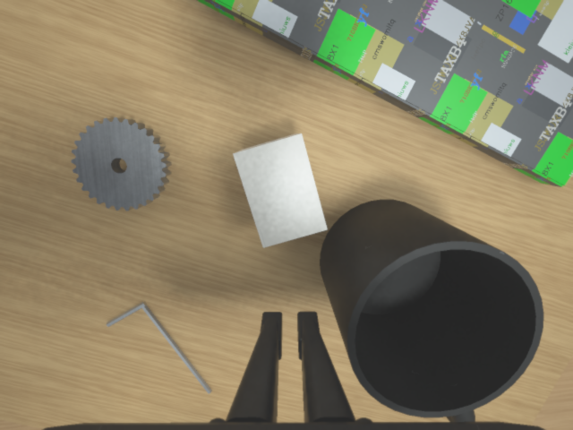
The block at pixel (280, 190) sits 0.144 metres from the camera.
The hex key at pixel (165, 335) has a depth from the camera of 0.204 metres.
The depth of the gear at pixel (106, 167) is 0.172 metres.
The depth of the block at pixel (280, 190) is 0.144 metres.
